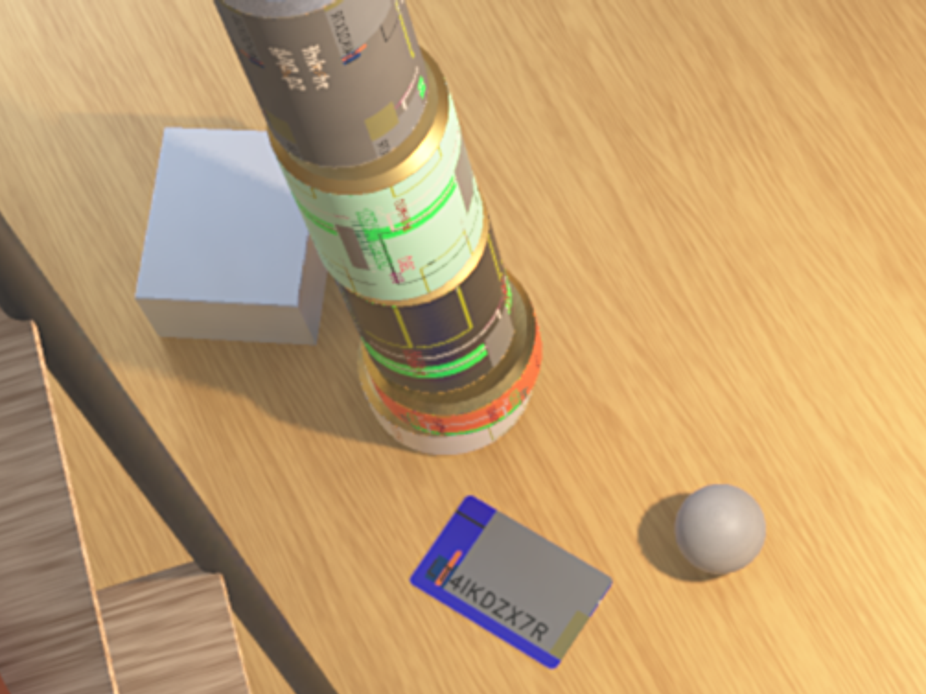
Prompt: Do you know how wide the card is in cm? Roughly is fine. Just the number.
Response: 5

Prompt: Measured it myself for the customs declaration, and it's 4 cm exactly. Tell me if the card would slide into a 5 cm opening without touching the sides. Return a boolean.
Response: true

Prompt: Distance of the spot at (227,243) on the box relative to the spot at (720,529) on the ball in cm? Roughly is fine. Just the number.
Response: 22

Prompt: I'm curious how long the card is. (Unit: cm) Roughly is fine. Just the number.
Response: 6

